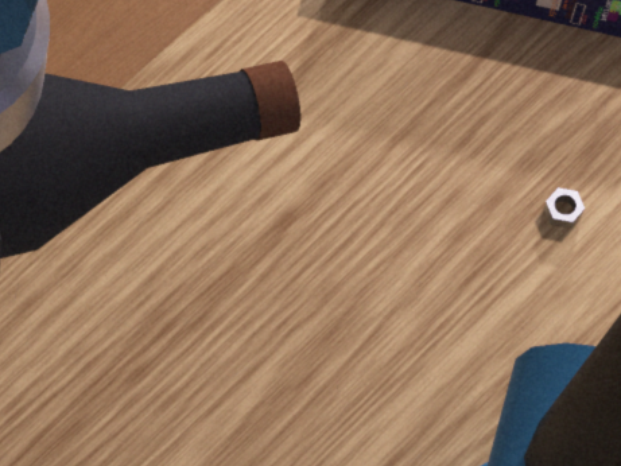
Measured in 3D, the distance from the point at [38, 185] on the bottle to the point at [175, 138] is 2.5 inches.
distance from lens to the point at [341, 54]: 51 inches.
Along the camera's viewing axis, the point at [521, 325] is 48.3 inches out.
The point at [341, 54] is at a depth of 51 inches.
